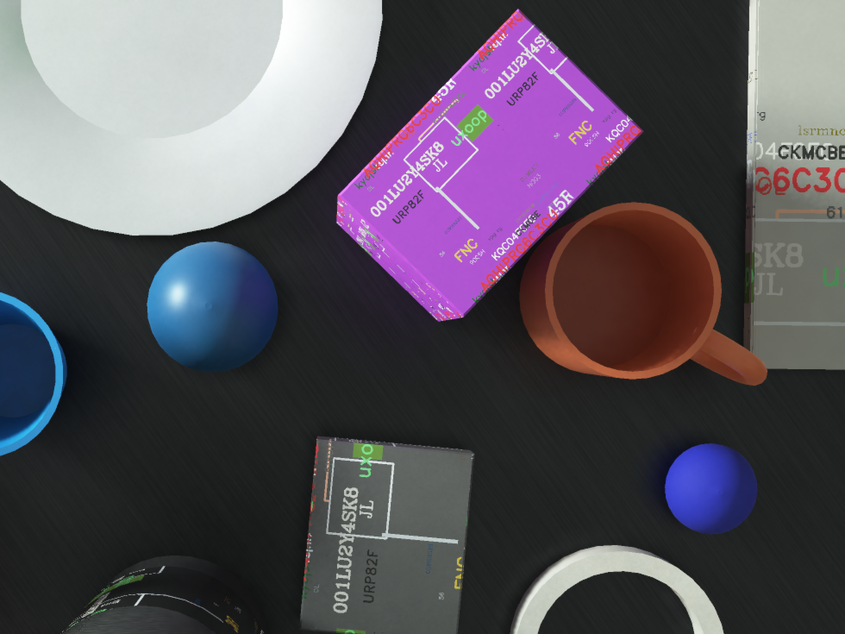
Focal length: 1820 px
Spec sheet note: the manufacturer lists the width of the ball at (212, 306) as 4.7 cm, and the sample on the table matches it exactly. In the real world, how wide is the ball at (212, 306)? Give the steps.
True span ≈ 4.7 cm (given)
There's nothing to calculate: the width is 4.7 cm.
